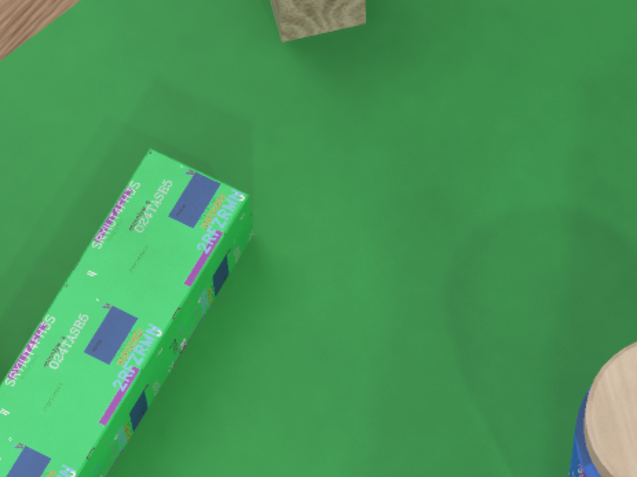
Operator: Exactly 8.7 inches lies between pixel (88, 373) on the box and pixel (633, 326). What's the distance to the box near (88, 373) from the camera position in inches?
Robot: 45.2 inches
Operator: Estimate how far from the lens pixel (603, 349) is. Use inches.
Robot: 46.7 inches
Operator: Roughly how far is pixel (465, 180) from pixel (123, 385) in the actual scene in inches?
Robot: 6.9 inches
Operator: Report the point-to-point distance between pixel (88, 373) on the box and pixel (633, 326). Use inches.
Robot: 8.7 inches
